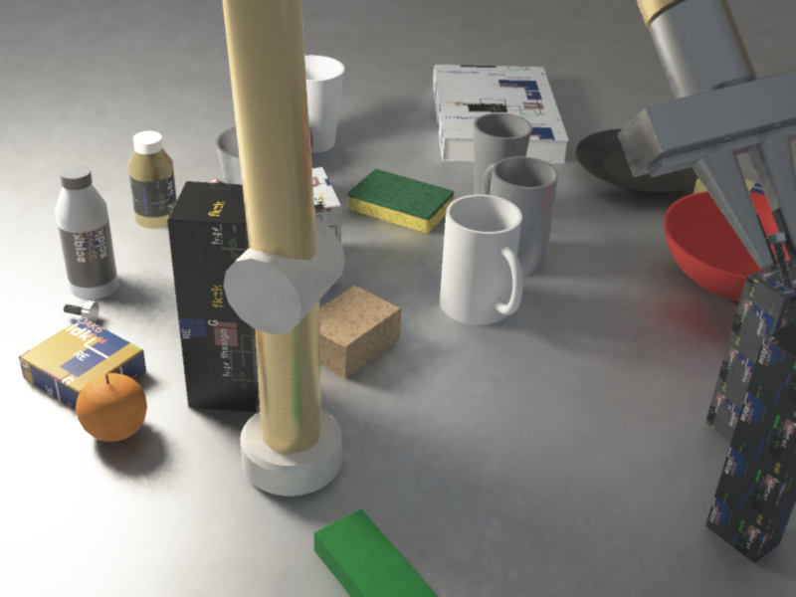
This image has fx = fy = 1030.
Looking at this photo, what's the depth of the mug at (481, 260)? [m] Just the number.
1.015
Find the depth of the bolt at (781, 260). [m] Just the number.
0.603
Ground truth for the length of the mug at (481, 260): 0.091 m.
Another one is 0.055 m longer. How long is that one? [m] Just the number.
0.146
